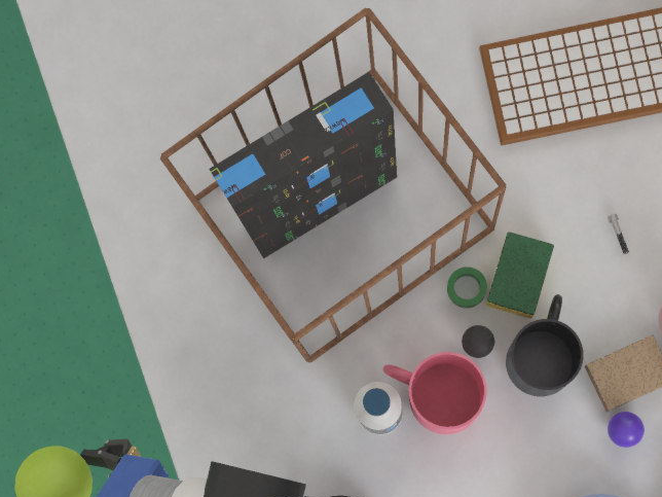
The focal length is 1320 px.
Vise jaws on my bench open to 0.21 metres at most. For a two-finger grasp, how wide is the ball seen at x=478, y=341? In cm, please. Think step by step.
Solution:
Depth ≈ 158.5 cm
Edges: (462, 341), (493, 341)
Apparent size = 493 - 462 = 31 px
Actual size = depth × apparent size / focal length = 158.5 × 31 / 1320 = 3.7 cm
